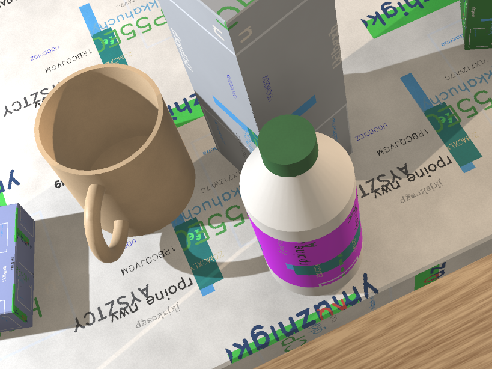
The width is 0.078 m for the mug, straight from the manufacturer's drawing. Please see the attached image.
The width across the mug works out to 0.078 m.
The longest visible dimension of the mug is 0.118 m.
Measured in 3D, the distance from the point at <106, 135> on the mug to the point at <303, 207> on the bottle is 0.209 m.
